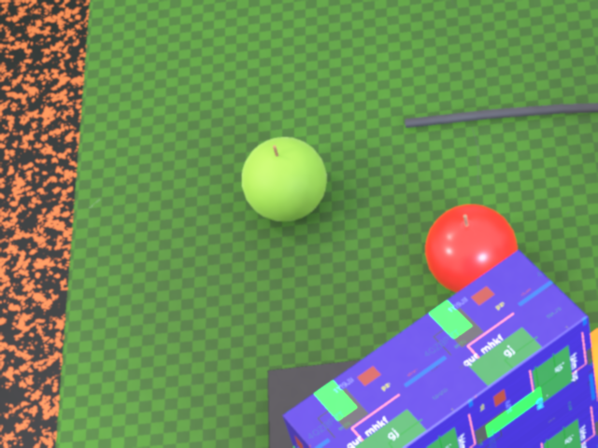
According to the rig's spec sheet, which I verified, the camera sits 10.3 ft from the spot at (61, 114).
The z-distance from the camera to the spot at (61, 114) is 10.3 ft.
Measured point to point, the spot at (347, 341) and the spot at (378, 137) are 0.7 ft apart.
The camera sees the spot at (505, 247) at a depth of 5.5 ft.
